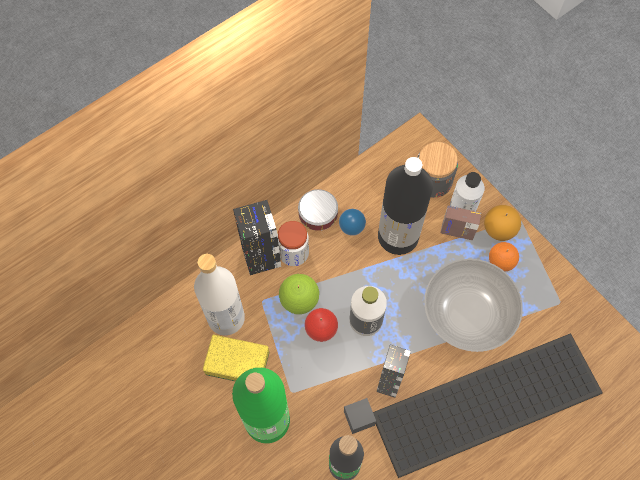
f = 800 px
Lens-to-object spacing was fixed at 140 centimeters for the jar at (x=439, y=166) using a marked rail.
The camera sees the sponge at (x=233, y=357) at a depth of 132 centimeters.
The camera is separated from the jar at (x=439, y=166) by 140 centimeters.
